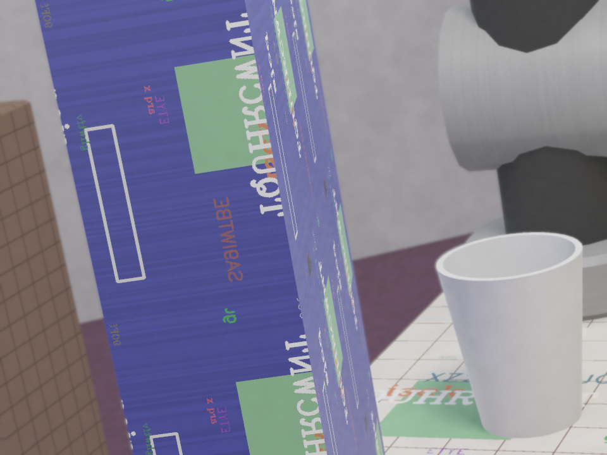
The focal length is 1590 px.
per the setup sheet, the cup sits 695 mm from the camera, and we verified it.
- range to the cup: 695 mm
